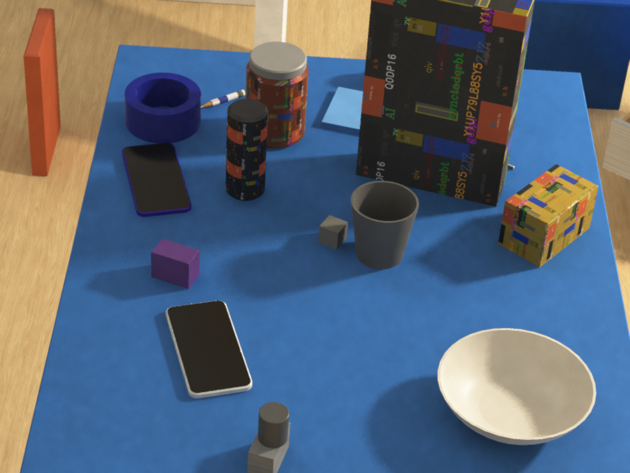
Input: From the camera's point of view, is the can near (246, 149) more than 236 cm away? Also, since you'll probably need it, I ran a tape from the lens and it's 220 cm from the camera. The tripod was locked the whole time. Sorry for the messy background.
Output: No
